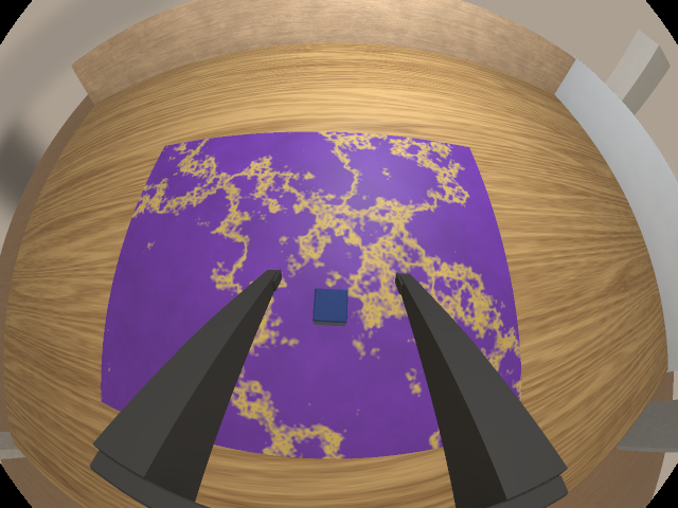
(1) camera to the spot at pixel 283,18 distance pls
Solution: Around 453mm
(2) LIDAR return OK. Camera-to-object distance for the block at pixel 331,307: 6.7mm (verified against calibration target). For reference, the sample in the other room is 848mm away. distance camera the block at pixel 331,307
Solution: 6.7mm can't be right. It looks like about 227mm.
